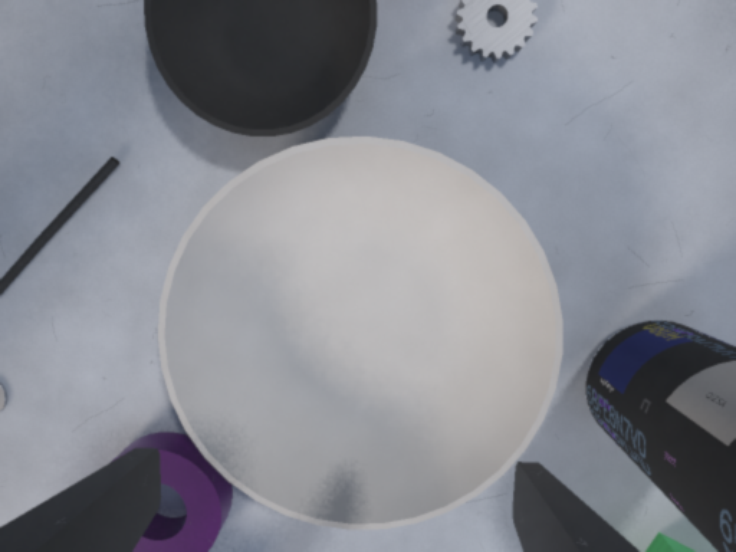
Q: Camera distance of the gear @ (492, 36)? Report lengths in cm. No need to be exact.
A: 23
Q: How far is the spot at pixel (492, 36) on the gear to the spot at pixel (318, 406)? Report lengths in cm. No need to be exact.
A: 19
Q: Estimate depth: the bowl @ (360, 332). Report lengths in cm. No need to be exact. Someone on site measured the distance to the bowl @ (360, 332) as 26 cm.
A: 26
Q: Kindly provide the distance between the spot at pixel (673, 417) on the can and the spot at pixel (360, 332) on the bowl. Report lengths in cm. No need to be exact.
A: 14
